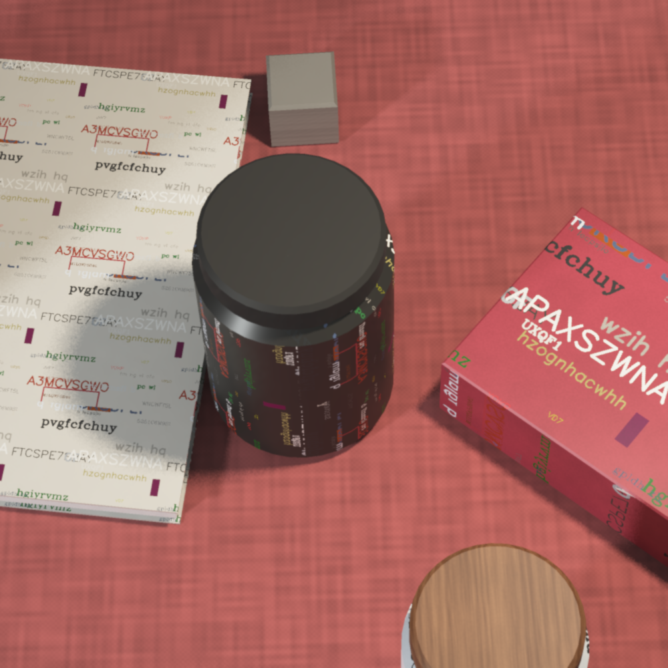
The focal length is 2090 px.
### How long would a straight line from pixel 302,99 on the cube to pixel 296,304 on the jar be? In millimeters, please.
175 millimetres

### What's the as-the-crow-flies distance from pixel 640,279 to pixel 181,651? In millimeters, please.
232 millimetres

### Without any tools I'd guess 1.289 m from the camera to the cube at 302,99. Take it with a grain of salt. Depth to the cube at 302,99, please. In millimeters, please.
889 millimetres

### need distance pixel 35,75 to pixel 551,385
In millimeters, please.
277 millimetres

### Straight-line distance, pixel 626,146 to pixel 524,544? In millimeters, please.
195 millimetres

